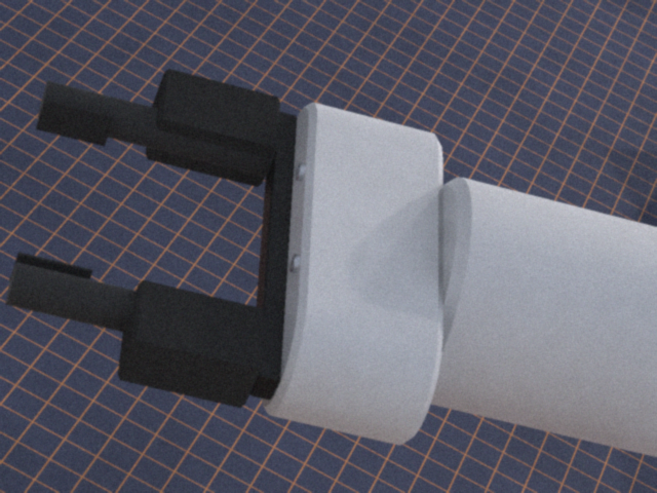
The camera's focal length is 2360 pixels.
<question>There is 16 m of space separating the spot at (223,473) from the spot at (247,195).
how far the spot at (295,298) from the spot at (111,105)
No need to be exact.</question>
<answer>approx 8 centimeters</answer>
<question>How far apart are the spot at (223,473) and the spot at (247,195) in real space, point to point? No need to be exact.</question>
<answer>16 m can't be right. It looks like about 16 centimeters.</answer>
